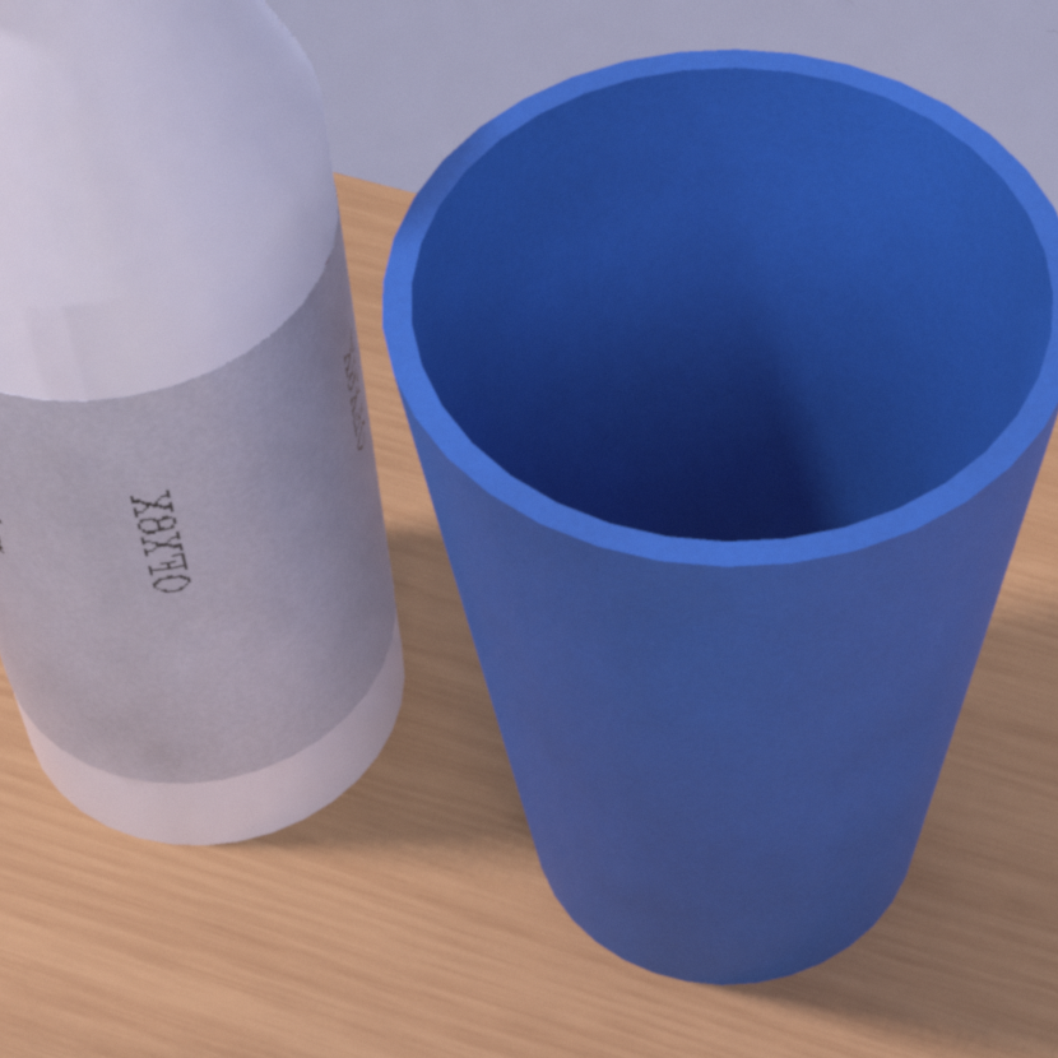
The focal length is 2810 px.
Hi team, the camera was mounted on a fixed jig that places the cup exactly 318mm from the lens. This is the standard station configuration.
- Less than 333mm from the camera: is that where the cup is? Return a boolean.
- true
